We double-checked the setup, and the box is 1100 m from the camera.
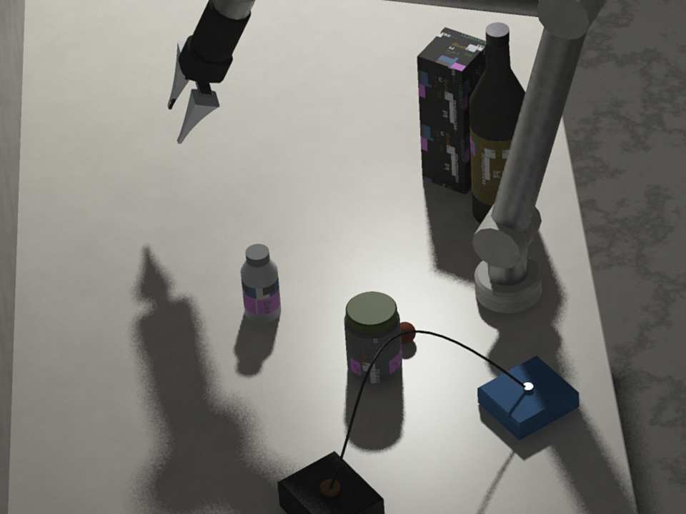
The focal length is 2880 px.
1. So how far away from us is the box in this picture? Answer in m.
About 3.75 m, going by the photo. Is 1100 m a typo?
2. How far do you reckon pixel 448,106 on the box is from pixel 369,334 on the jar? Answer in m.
~0.38 m
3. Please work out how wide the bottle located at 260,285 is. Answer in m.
~0.05 m
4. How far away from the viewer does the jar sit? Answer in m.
~3.52 m
